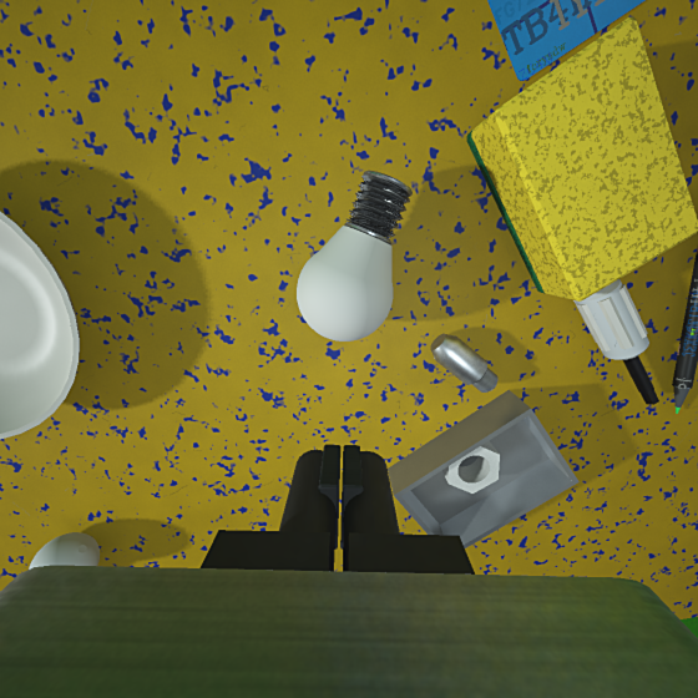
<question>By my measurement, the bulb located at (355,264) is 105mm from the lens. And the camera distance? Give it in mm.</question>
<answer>105mm</answer>
